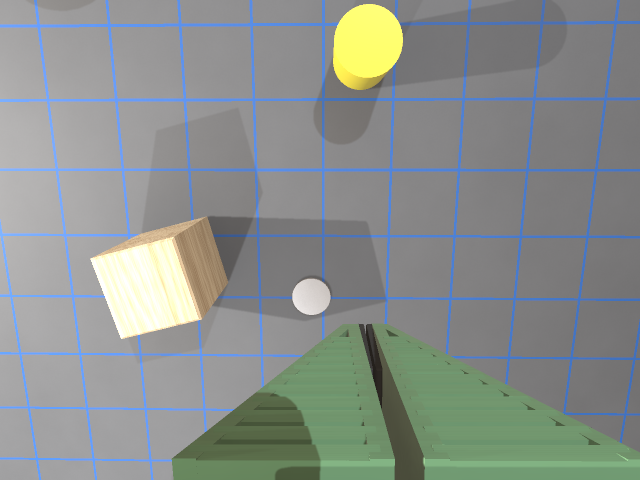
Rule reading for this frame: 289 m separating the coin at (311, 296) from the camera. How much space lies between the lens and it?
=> 289 m can't be right. It looks like about 289 millimetres.
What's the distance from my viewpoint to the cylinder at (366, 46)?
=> 209 millimetres
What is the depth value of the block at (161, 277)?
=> 224 millimetres
